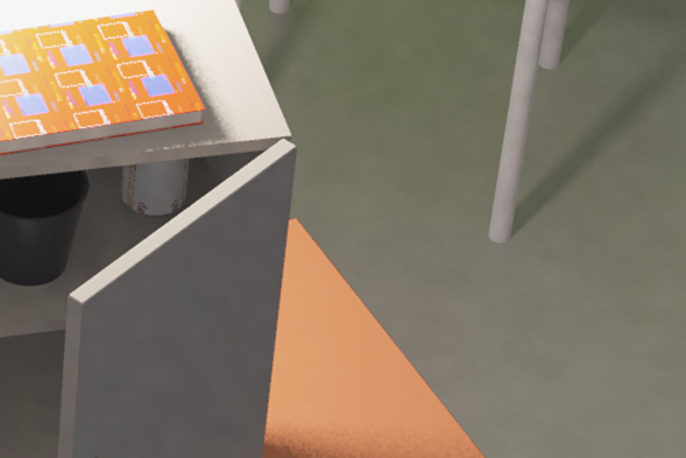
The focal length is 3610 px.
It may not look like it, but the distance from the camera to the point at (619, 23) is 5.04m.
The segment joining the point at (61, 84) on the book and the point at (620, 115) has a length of 2.17m.
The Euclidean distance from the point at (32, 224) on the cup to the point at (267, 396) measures 0.27m.
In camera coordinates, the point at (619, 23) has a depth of 5.04m.
